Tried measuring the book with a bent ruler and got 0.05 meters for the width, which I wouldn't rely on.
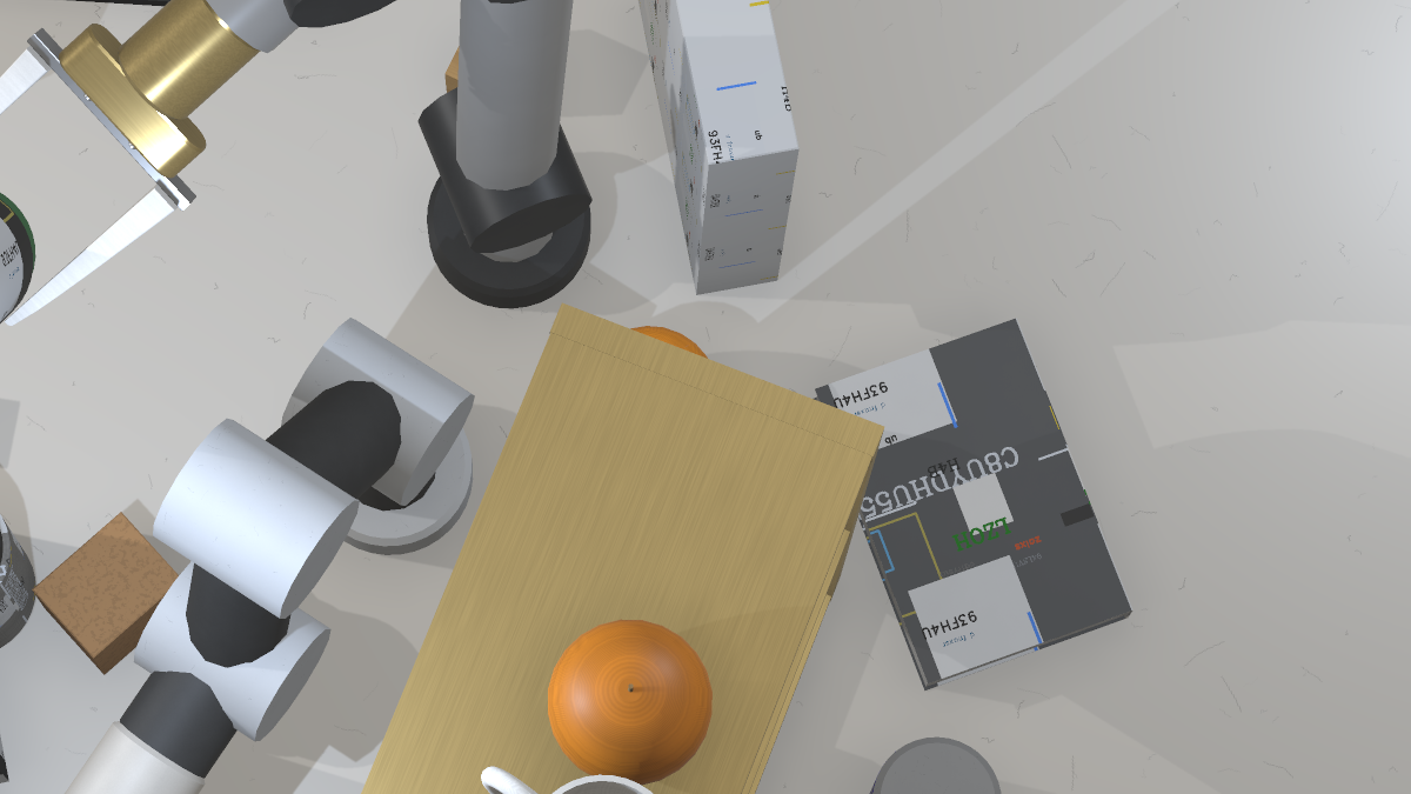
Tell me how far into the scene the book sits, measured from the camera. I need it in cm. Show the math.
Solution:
Physical size: about 13.4 cm
Endpoints: (867, 543), (1074, 463)
Apparent size = sqrt((1074 - 867)^2 + (543 - 463)^2) = 222 px
Focal length: about 4260 px
Depth = focal length * physical size / apparent size = 4260 * 13.4 / 222 = 257.1 cm
